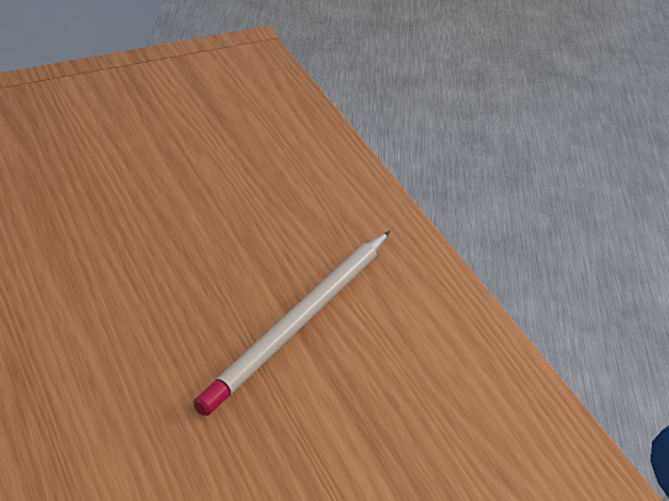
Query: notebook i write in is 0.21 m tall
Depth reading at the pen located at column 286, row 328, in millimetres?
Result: about 374 mm
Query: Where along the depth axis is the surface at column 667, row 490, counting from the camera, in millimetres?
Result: about 879 mm
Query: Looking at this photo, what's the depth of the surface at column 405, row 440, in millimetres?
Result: about 350 mm
